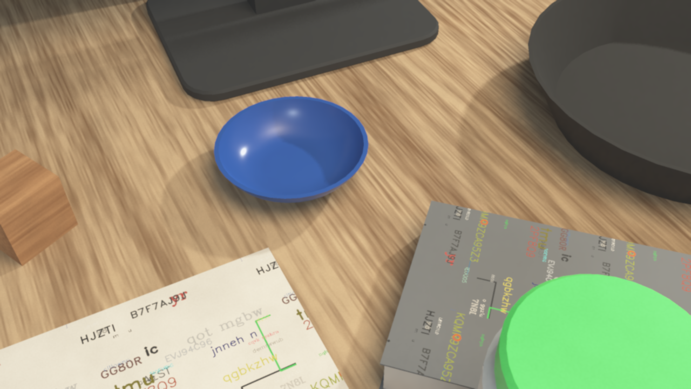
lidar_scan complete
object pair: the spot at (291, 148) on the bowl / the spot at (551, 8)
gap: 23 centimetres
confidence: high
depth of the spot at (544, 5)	64 centimetres
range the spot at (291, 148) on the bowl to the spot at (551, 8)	23 centimetres
